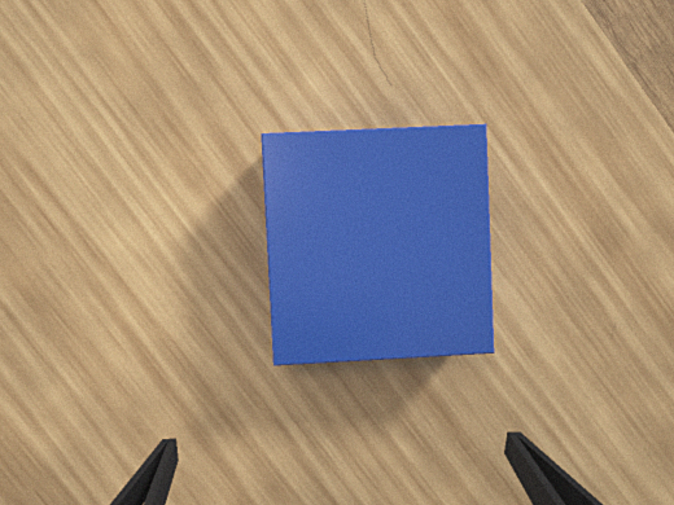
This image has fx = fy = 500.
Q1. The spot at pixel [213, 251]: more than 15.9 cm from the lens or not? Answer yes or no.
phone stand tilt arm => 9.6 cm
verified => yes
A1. yes

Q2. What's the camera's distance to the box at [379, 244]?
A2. Somewhere near 21.6 cm.

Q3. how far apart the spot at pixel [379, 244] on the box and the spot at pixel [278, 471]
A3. roughly 12.9 cm

